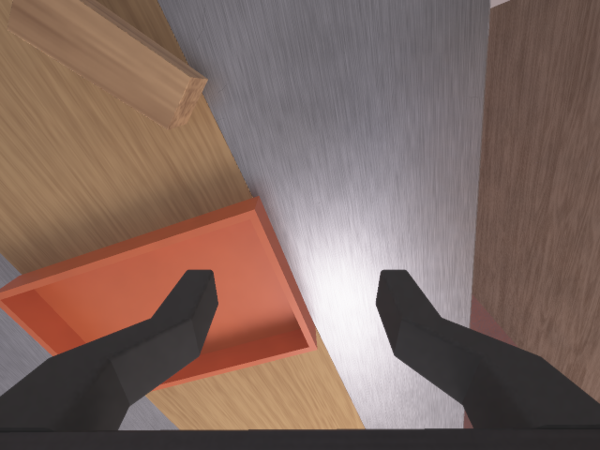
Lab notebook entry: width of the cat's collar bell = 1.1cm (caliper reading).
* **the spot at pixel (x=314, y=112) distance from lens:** 17.7cm
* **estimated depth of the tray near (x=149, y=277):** 22.5cm
